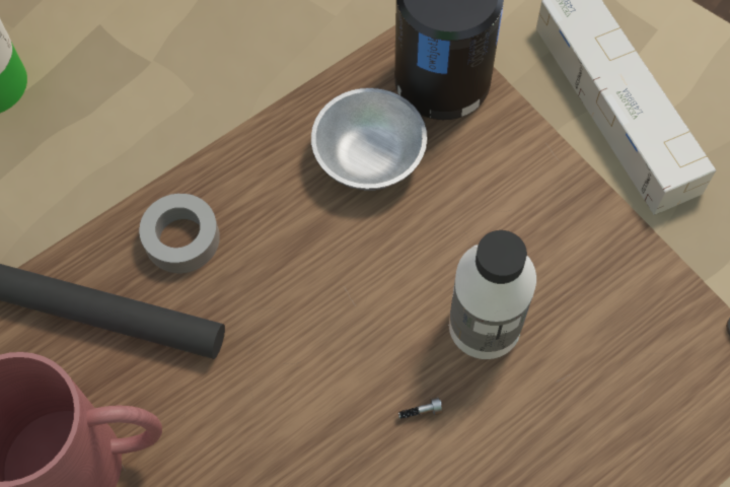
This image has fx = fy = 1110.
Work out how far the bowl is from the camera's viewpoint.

83.1 cm

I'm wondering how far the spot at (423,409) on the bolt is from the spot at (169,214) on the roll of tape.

23 cm

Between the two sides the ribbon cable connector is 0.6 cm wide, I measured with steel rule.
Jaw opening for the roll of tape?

5.4 cm

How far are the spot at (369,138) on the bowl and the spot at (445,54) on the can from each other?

10.2 cm

